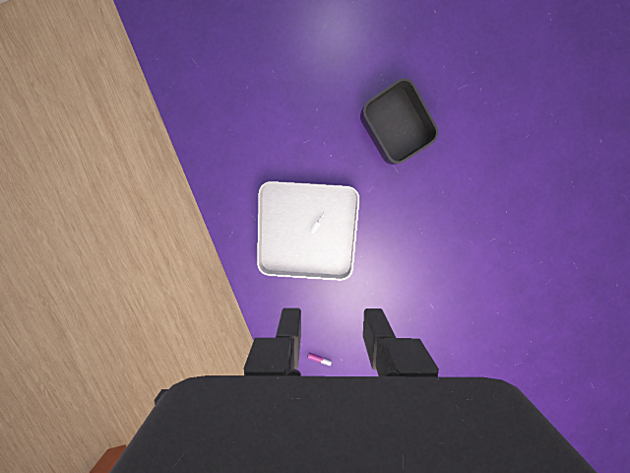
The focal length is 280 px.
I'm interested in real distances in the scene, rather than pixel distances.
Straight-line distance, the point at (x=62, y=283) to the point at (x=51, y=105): 0.72 meters.
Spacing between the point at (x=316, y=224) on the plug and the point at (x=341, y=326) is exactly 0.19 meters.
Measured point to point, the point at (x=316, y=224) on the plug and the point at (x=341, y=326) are 0.19 meters apart.
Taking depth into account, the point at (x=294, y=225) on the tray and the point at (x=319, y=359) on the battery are 0.24 meters apart.
